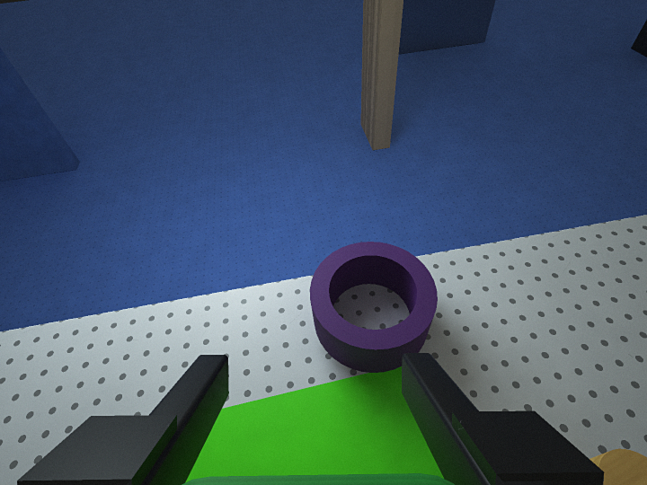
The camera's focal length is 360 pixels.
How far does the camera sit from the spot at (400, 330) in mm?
289
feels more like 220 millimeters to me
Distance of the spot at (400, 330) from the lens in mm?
289
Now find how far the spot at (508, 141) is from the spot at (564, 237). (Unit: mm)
1391
